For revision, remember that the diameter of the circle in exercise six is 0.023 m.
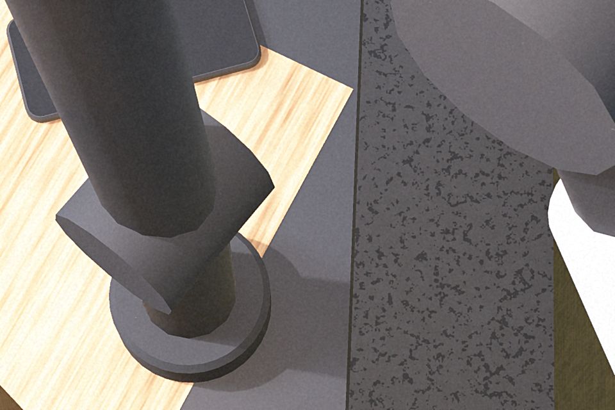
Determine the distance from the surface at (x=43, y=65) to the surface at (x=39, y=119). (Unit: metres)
Roughly 0.418 m.
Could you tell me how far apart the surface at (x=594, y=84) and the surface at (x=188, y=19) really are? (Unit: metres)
Roughly 0.63 m.
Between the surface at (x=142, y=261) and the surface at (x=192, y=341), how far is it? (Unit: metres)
Roughly 0.195 m.
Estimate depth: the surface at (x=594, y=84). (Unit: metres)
Roughly 0.356 m.
